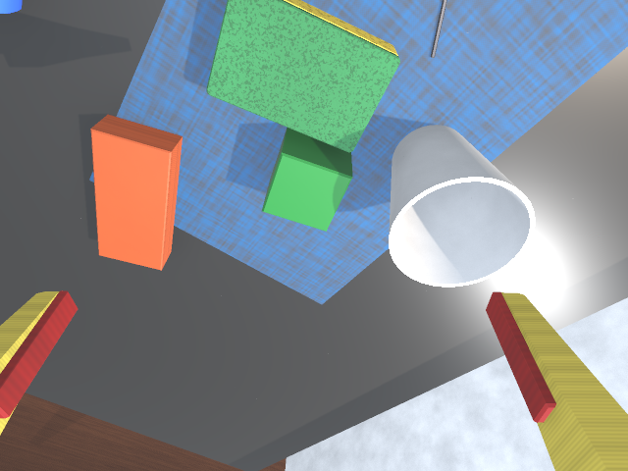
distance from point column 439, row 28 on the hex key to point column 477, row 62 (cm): 3.9
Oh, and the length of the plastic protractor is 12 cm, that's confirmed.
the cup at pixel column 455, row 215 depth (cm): 31.5
